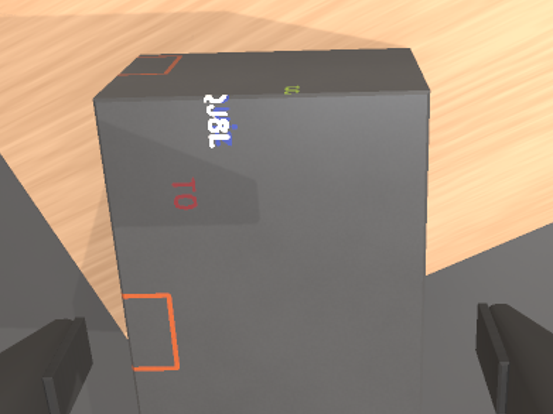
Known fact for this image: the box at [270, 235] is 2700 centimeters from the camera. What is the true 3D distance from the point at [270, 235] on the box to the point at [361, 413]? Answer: around 6 centimeters
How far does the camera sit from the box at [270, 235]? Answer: That 2700 centimeters doesn't fit this picture. I'd estimate 20.1 centimeters.
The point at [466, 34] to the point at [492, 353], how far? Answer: around 12.1 centimeters
